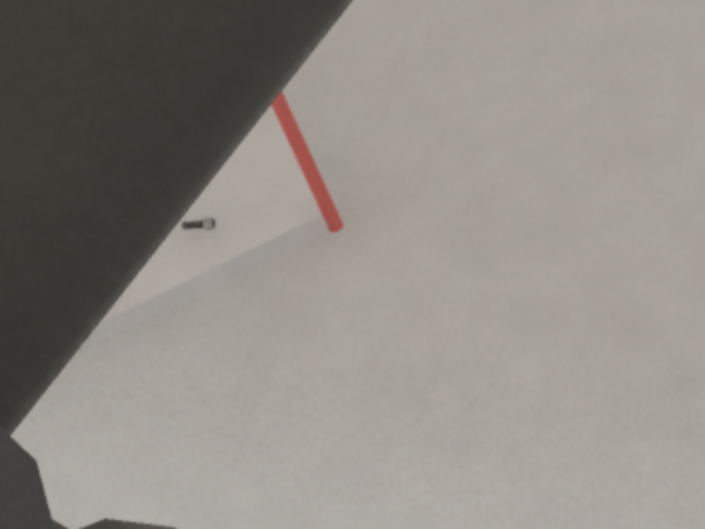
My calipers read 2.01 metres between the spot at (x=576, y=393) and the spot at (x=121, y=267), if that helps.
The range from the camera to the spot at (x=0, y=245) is 0.87 metres.
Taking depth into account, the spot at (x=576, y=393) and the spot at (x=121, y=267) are 2.01 metres apart.
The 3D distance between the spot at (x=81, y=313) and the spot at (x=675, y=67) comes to 2.26 metres.
